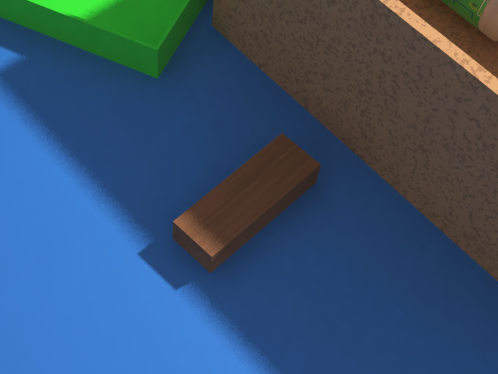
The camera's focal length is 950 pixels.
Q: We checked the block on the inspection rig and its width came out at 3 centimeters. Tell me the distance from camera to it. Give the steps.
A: Actual size = 3.0 cm, as given
Opposite edges: (226, 178), (266, 224)
Size in pixels = sqrt((266 - 226)**2 + (224 - 178)**2) = 61 px
Distance = focal length * actual size / size in pixels = 950 * 3.0 / 61 = 46.7 cm
